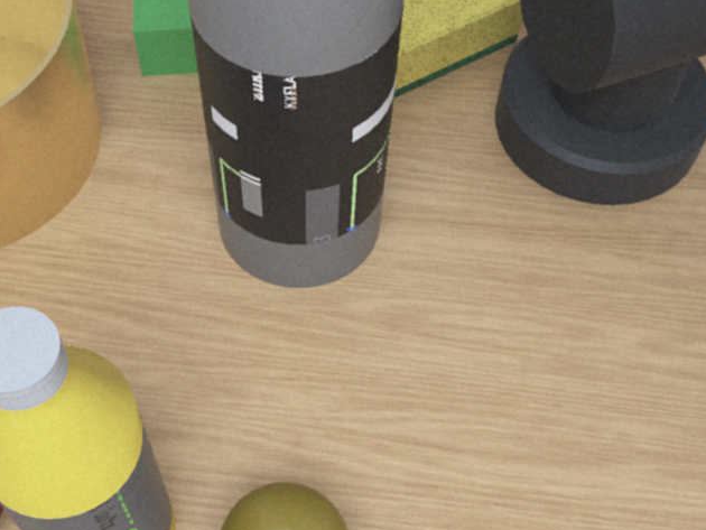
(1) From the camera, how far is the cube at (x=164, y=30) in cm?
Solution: 57.7
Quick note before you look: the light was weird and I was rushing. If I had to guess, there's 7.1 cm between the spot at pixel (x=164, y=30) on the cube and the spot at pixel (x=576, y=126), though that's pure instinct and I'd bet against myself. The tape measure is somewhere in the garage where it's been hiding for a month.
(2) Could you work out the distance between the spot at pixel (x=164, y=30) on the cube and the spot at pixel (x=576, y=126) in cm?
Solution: 23.4
